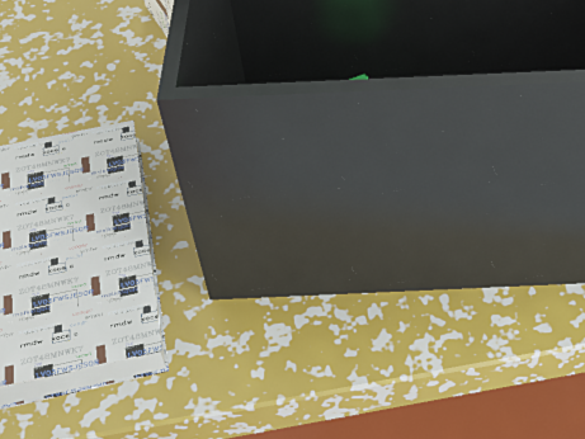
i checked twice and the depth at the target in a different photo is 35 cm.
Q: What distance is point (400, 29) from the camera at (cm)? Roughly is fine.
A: About 81 cm.
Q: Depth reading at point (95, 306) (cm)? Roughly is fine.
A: About 72 cm from the camera.
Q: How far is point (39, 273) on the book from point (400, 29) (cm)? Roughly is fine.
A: Estimated: 29 cm.
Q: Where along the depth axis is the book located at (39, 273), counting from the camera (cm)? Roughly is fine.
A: Its depth is about 74 cm.
